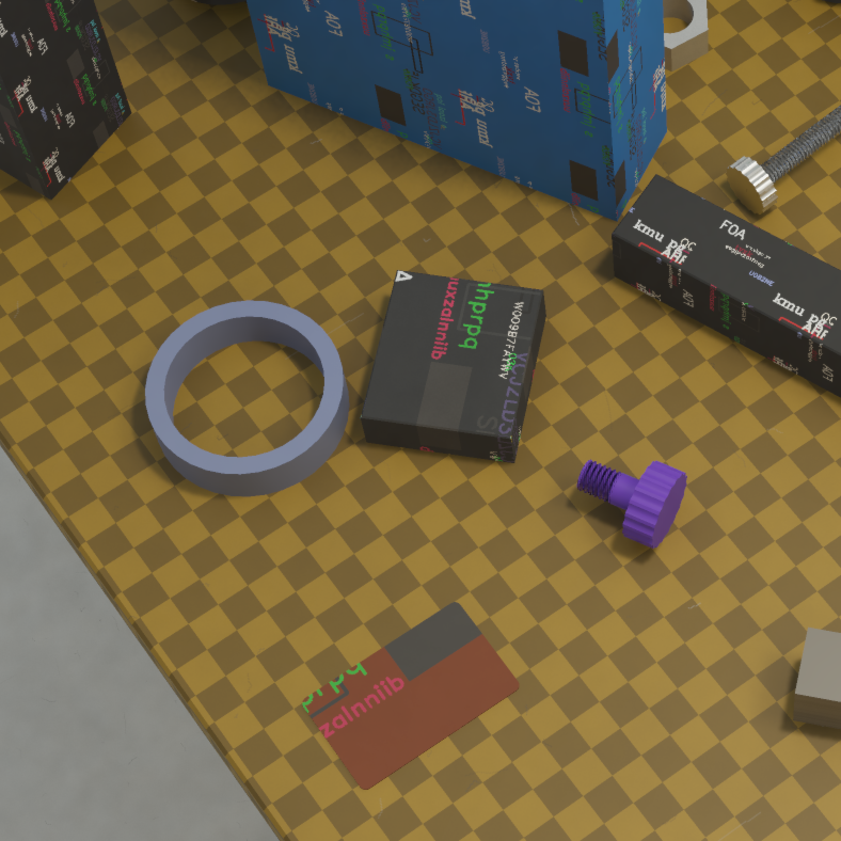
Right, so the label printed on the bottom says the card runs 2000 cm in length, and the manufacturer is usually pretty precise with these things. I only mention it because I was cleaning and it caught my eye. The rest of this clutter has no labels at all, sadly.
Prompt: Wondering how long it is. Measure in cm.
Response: Roughly 8 cm. The 2000 cm figure must have the wrong number or unit.

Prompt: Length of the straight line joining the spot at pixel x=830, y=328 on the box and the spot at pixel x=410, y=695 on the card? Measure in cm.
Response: 26 cm

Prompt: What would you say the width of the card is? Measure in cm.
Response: 5 cm

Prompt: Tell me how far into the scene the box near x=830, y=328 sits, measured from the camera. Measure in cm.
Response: 129 cm

